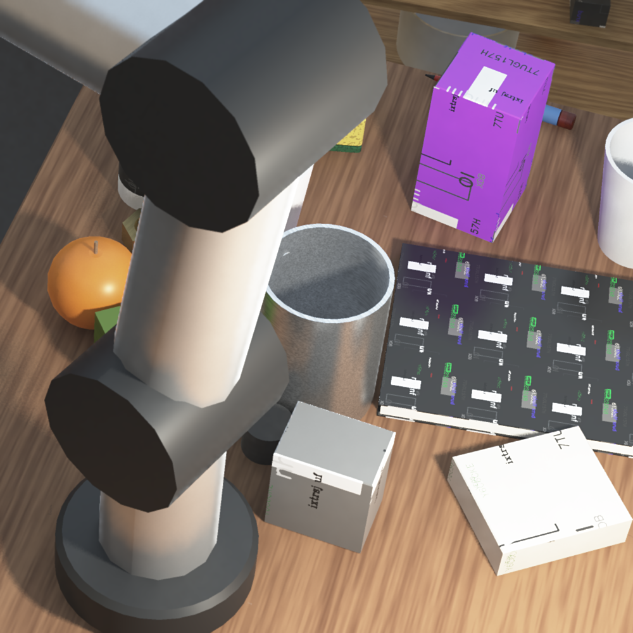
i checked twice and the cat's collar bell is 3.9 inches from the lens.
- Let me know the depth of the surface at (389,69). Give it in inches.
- 64.9 inches.
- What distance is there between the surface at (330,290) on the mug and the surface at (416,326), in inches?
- 2.9 inches.
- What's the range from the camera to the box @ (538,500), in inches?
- 53.2 inches.
